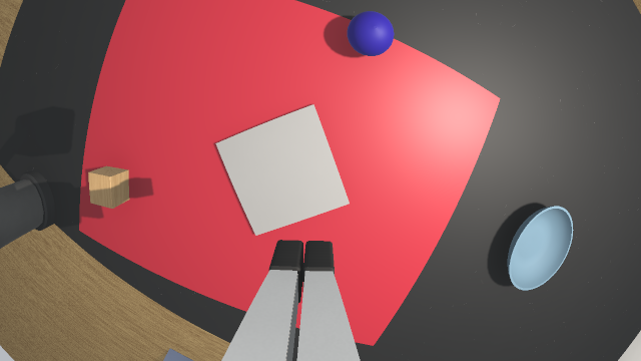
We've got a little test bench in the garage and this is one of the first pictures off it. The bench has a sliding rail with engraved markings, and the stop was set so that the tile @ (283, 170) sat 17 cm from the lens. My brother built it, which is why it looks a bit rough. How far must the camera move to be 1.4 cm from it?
15.6 cm

